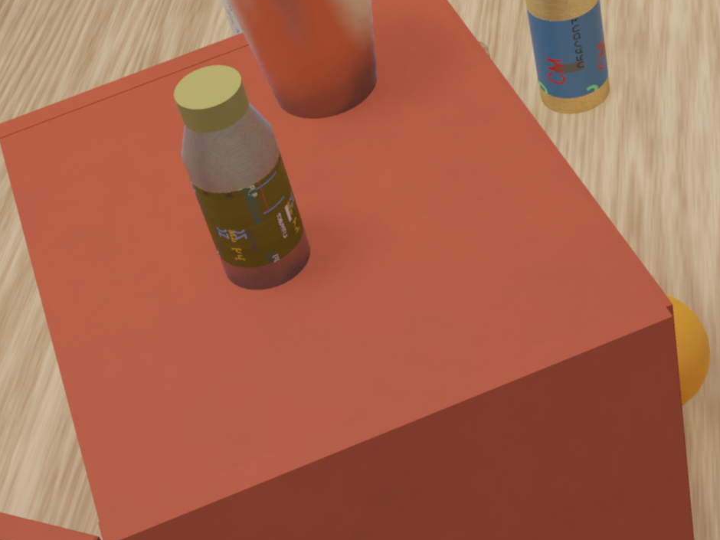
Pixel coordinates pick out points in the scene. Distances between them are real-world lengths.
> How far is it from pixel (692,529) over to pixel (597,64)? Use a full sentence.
The segment joining pixel (692,529) and pixel (597,64) has a length of 17.8 inches.
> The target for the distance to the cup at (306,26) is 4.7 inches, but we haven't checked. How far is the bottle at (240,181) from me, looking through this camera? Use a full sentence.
The range from the camera to the bottle at (240,181) is 26 inches.
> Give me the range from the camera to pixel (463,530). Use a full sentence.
Pixel (463,530) sits 27.1 inches from the camera.
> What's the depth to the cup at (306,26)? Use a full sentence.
The cup at (306,26) sits 29.2 inches from the camera.
